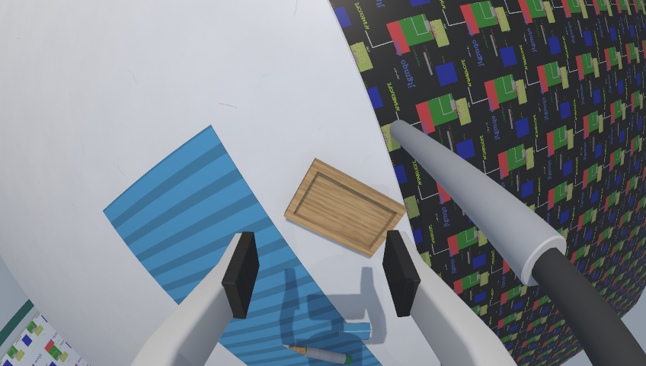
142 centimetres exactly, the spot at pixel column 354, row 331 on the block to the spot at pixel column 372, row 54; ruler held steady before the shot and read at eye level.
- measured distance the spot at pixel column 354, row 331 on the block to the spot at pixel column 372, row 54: 142 centimetres
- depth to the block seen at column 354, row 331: 44 centimetres
